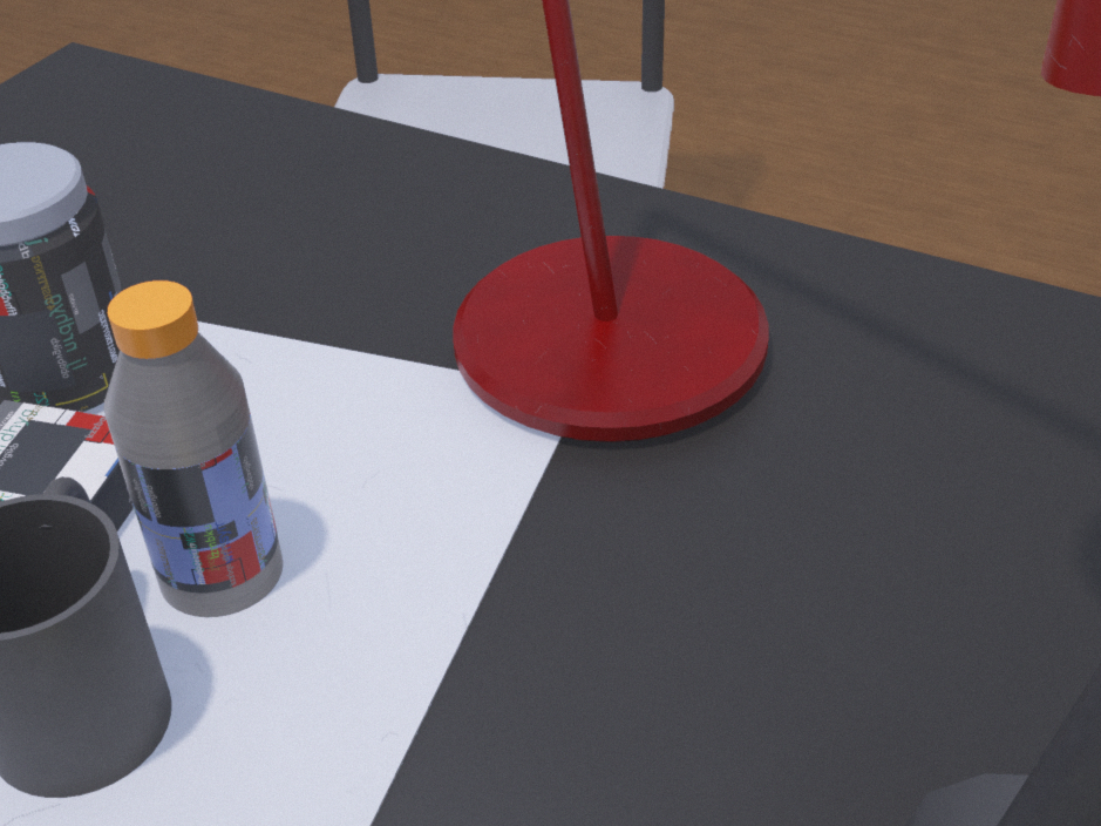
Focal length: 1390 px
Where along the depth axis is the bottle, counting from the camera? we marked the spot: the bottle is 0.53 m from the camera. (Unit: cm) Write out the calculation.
Depth ≈ 53.0 cm (from the question)
So the depth is 53.0 cm.
